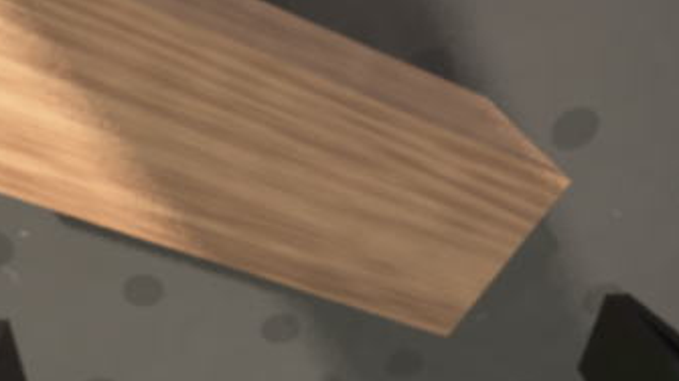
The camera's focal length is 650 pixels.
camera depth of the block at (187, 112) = 0.13 m
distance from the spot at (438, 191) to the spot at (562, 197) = 0.084 m
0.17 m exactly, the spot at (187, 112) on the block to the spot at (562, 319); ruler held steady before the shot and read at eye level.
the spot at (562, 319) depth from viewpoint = 0.246 m
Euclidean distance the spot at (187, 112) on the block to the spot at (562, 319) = 0.17 m
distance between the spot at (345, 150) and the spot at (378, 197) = 0.014 m
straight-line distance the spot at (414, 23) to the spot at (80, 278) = 0.127 m
